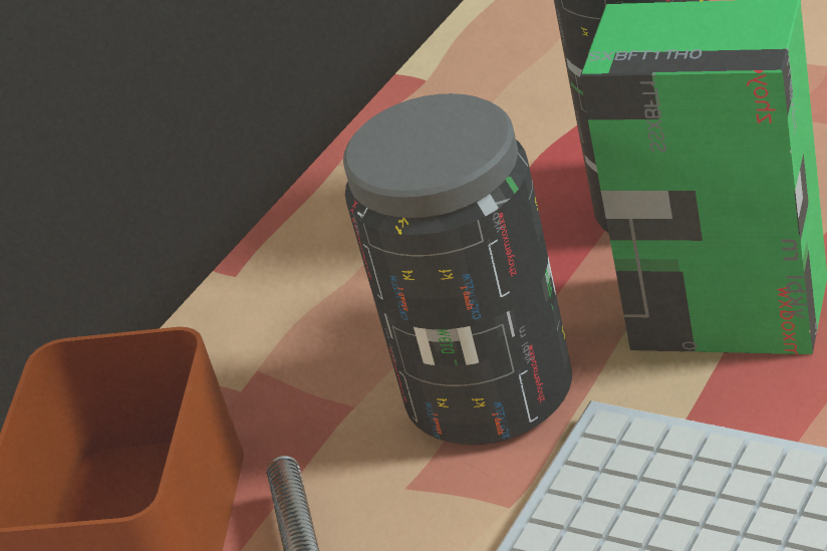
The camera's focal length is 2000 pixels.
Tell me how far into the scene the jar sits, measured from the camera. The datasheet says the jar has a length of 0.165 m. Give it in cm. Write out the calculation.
Physical span ~ 16.5 cm (your figure)
Endpoints: (416, 99), (501, 439)
Span in pixels = sqrt((501 - 416)**2 + (439 - 99)**2) = 350 px
Depth = focal length * physical span / span in pixels = 2000 * 16.5 / 350 = 94.3 cm
